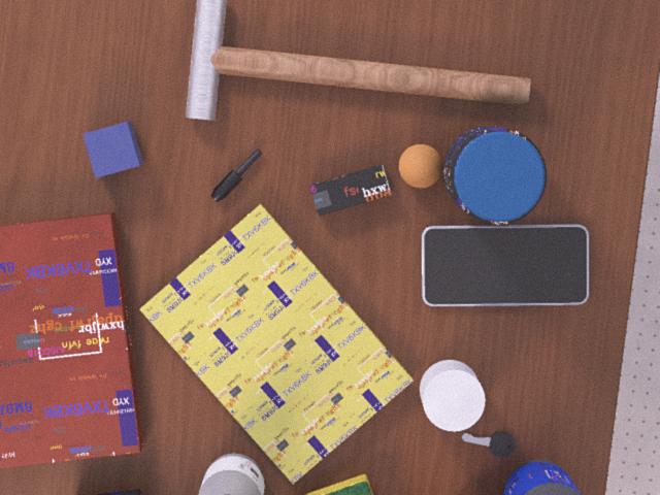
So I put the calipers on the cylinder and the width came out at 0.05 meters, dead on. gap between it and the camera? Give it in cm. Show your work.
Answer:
Physical size = 5.0 cm (from the question)
Endpoints: (425, 409), (479, 381)
Size in the image = √((479 − 425)² + (409 − 381)²) = 61 px
Focal length ≈ 2050 px
Depth = focal length × physical size ÷ size in the image = 2050 × 5.0 ÷ 61 = 168.0 cm
